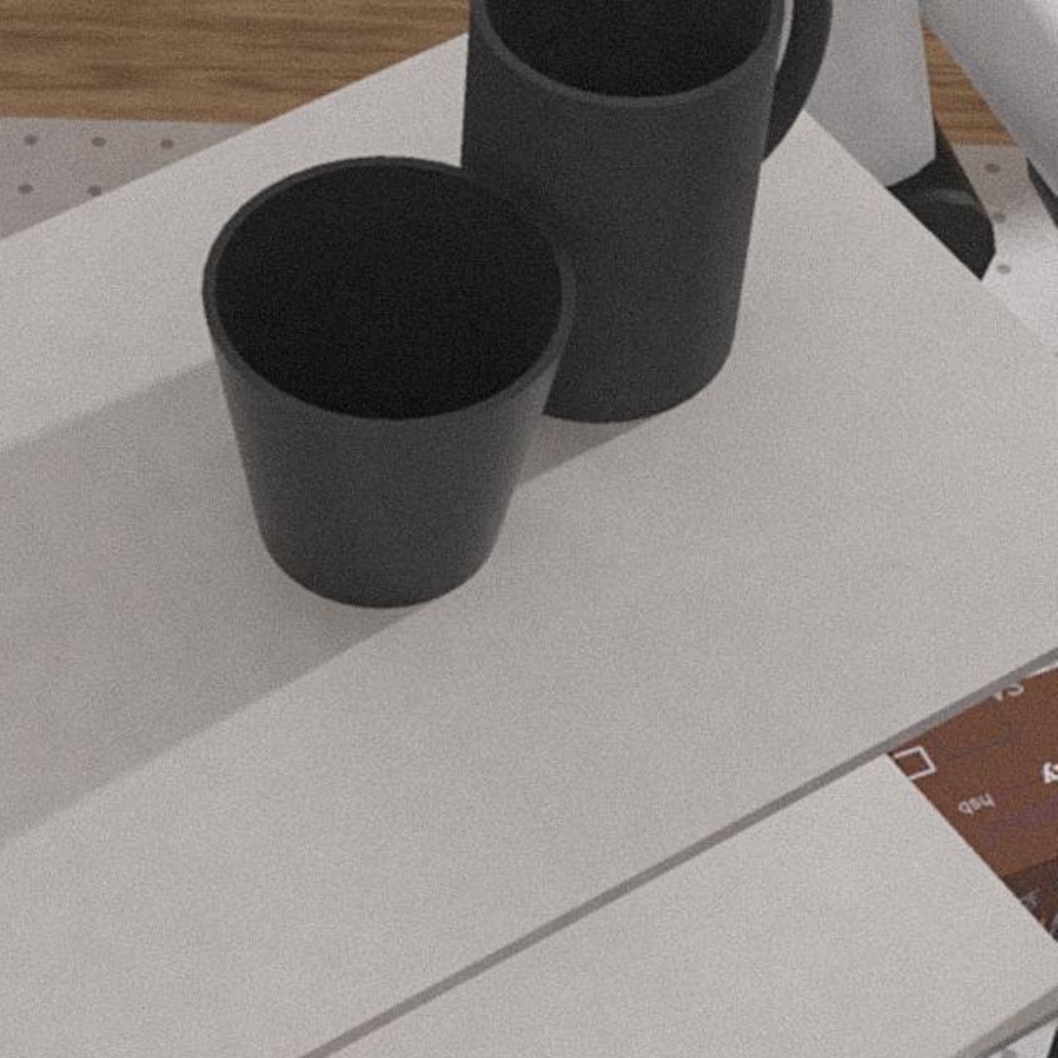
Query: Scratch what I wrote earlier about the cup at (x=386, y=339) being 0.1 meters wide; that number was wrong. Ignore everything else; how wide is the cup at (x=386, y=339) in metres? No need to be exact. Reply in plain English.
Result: It measures about 0.08 meters.
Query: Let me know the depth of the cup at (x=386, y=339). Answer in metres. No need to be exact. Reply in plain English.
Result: 0.89 meters or so.
